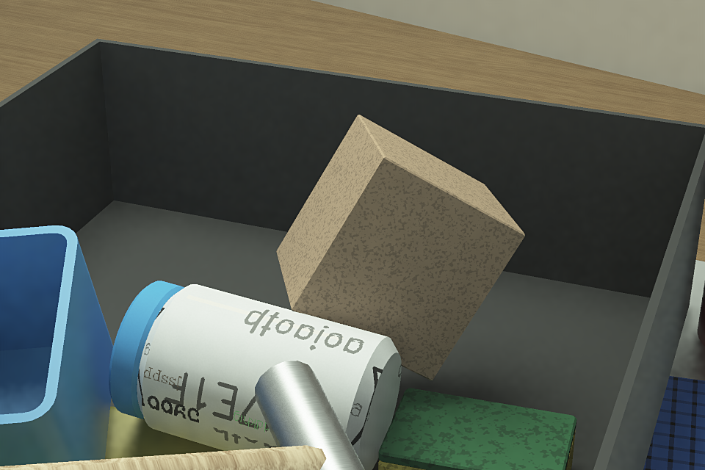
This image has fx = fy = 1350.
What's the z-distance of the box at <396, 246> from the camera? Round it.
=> About 64 cm
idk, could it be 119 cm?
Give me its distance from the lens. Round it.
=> About 64 cm
